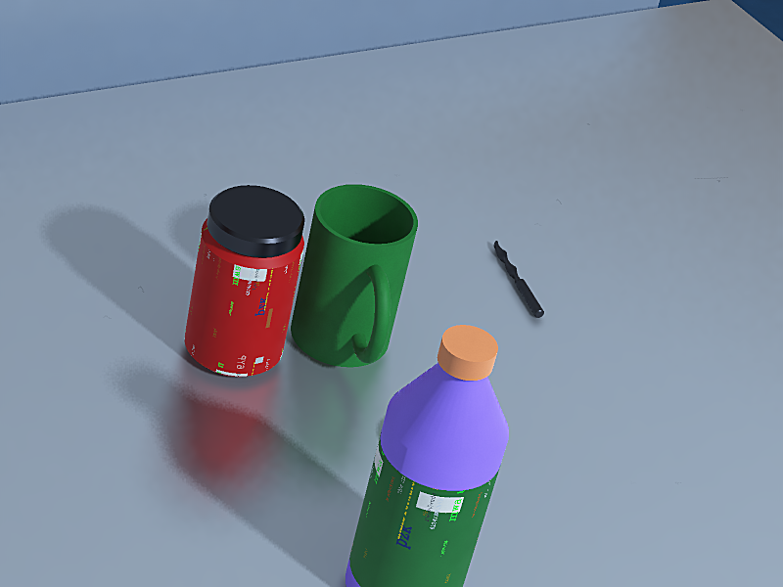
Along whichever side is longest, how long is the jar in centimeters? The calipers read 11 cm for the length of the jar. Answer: 11 cm
